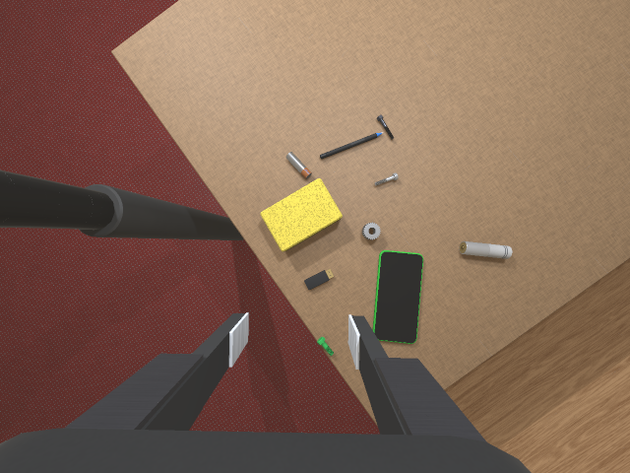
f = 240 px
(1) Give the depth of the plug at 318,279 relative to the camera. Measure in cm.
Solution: Close to 39.2 centimeters.
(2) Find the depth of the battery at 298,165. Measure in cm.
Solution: Somewhere near 39.3 centimeters.
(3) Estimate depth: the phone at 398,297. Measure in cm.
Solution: Estimated at 38.7 centimeters.
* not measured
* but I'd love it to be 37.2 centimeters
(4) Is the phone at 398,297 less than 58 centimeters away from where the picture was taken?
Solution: Yes
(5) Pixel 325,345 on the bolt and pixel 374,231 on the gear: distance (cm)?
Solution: About 20.4 centimeters apart.
